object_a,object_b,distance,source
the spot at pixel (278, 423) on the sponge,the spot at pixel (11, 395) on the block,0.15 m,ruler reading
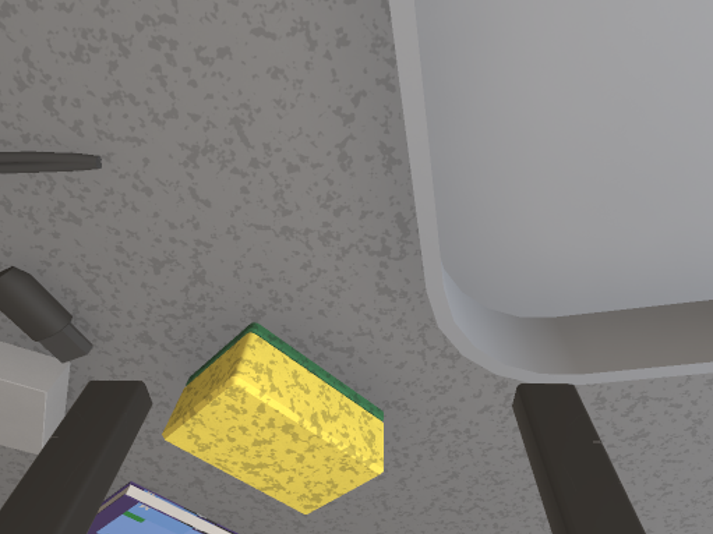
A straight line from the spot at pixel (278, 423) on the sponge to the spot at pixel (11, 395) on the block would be 0.15 m long.
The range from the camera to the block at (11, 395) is 0.25 m.
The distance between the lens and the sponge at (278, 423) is 0.22 m.
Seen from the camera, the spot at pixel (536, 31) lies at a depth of 0.16 m.
